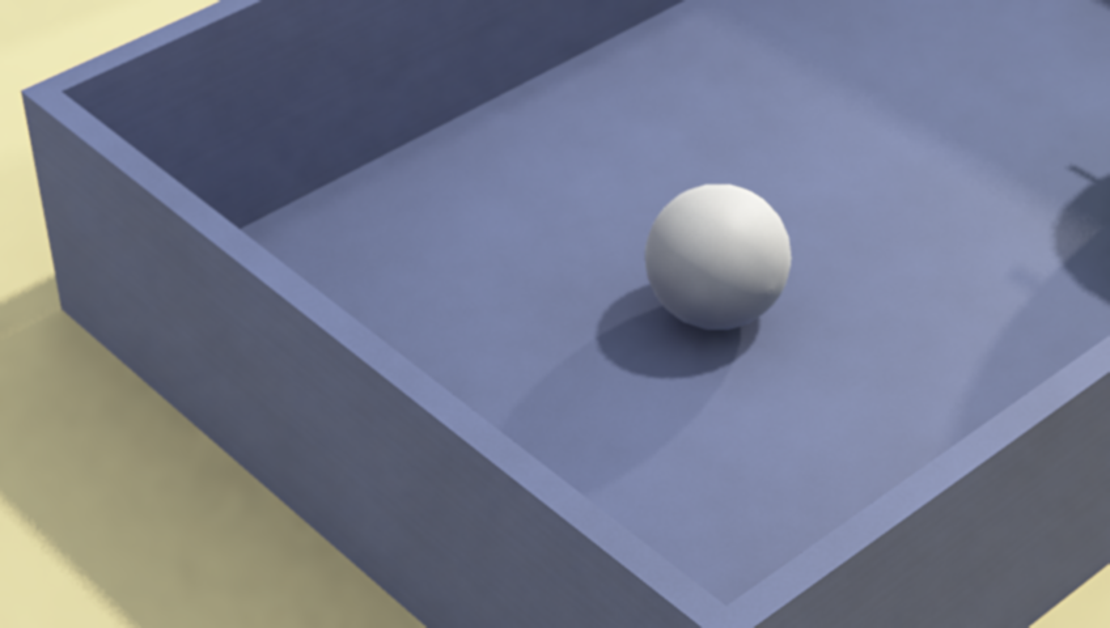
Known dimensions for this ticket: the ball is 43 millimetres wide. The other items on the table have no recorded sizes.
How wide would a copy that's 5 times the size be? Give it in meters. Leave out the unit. 0.215
